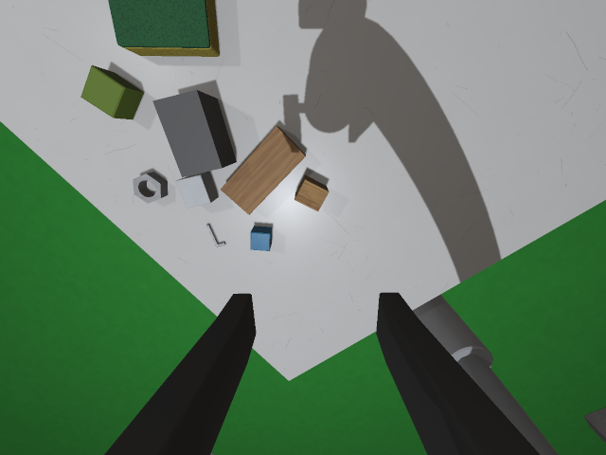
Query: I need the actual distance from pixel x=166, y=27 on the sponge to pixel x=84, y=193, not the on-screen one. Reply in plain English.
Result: That's roughly 10.7 in.
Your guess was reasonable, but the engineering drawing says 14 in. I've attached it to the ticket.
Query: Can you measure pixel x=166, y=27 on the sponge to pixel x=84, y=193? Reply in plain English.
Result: I get 14 in.
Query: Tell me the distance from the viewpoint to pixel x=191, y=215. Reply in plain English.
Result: Depth: 20.2 in.
